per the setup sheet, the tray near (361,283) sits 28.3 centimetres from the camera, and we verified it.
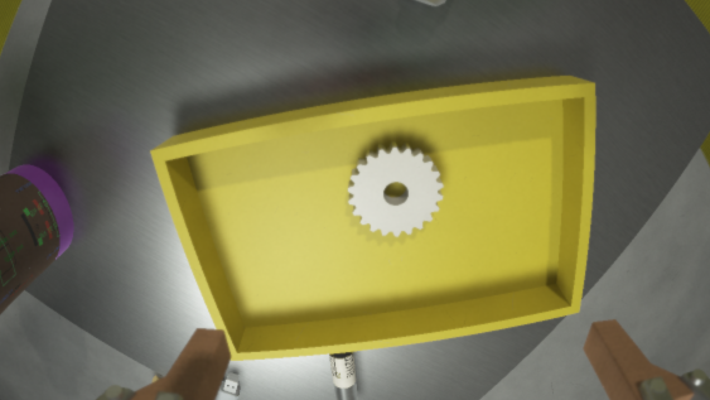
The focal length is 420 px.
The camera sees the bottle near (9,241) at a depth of 20.2 centimetres.
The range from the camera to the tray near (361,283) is 28.3 centimetres.
